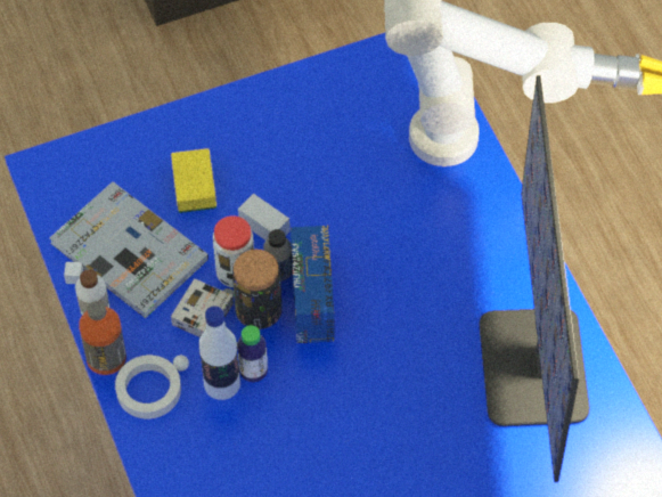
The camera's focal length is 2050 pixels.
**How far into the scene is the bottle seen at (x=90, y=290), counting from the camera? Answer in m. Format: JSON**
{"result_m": 3.4}

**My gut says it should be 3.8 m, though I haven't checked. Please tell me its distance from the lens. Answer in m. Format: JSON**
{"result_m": 3.4}

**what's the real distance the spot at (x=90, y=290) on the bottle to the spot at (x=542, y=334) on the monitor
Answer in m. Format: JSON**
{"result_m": 0.8}

